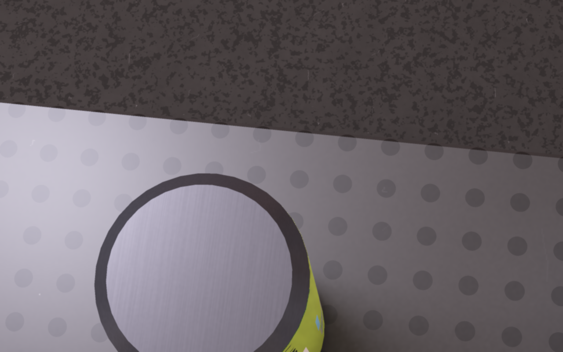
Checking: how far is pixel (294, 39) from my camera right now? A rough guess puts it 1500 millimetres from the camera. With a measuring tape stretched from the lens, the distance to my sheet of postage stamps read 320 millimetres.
1069 millimetres

